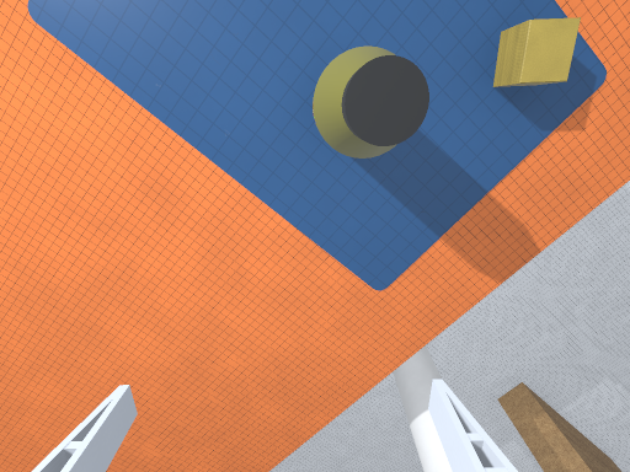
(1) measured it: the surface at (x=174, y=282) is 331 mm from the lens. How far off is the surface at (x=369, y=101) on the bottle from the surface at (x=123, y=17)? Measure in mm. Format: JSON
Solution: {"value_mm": 243}
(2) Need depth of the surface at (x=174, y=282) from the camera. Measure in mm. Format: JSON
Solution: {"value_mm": 331}
